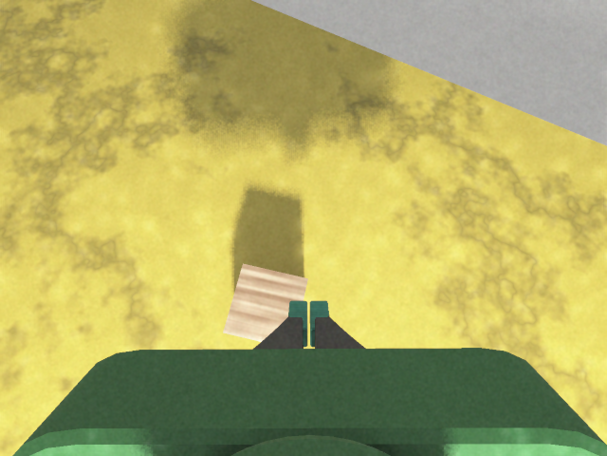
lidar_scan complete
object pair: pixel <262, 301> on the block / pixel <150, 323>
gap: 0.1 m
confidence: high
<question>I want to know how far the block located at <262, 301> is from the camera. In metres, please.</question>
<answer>0.196 m.</answer>
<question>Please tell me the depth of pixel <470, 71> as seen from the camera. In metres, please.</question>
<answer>1.634 m.</answer>
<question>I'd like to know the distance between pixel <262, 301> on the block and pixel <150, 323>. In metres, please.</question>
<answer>0.1 m</answer>
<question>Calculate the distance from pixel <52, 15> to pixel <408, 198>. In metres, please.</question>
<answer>0.414 m</answer>
